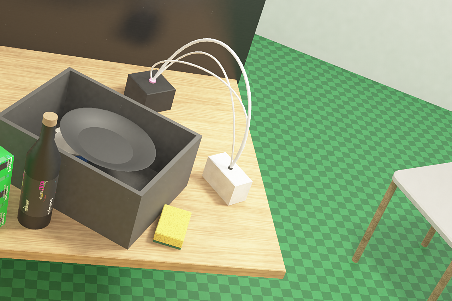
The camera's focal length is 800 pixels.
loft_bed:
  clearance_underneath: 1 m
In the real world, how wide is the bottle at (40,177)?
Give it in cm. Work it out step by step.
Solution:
Depth ≈ 174.7 cm
Opposite edges: (24, 167), (58, 173)
Span in the image = √((58 - 24)² + (173 - 167)²) = 35 px
True span = depth × span in the image / focal length = 174.7 × 35 / 800 = 7.6 cm
